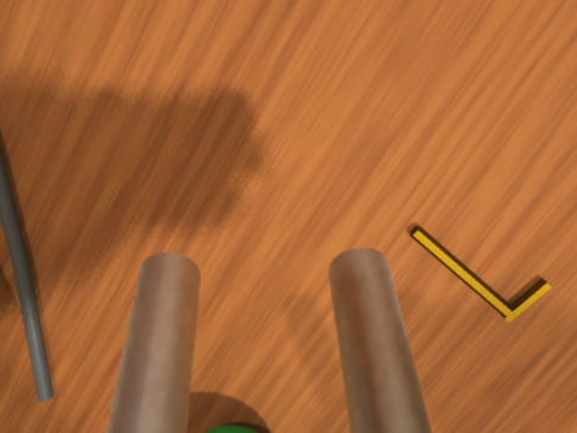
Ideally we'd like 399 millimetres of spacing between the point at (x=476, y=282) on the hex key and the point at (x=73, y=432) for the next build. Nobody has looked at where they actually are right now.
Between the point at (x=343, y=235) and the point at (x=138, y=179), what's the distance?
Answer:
82 millimetres.
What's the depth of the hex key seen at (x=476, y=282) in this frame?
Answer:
206 millimetres.
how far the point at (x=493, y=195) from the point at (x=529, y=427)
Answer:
105 millimetres.
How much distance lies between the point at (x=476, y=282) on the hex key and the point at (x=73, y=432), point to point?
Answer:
192 millimetres.
